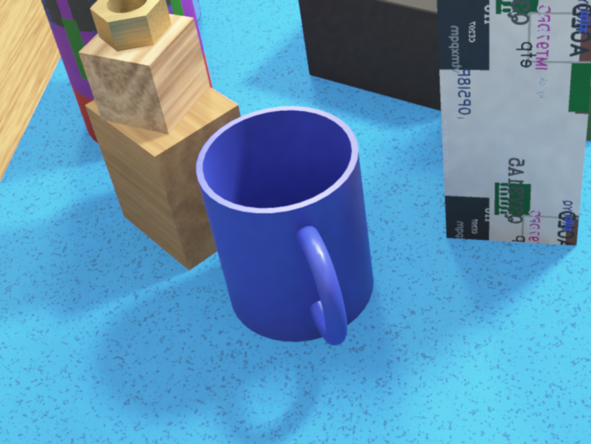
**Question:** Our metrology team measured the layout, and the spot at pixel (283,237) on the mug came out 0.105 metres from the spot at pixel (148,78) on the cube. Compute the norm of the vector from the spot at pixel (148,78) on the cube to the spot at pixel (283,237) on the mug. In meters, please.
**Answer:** 0.105

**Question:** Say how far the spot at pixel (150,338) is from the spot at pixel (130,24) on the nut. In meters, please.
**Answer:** 0.16

